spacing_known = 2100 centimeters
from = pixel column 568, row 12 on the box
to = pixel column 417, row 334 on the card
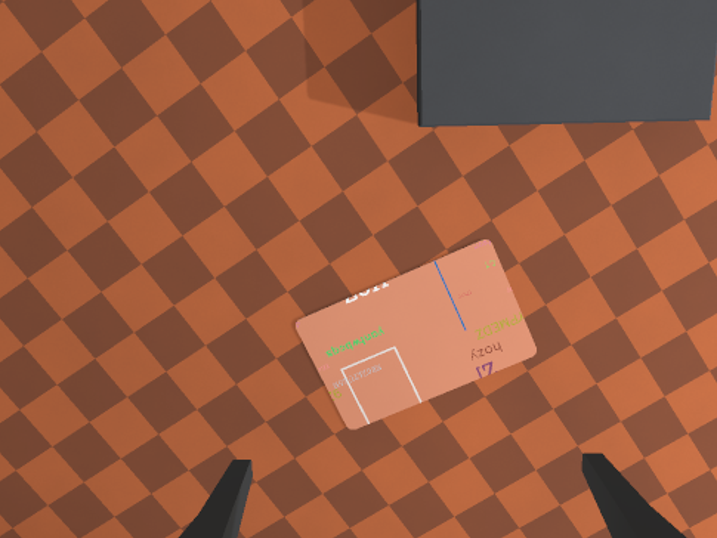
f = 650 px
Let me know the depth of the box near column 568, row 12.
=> approx. 21.1 centimeters
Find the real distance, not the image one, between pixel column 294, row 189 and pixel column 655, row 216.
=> approx. 14 centimeters
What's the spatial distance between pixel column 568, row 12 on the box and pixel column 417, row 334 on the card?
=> Roughly 13.2 centimeters. The 2100 centimeters figure must have the wrong number or unit.
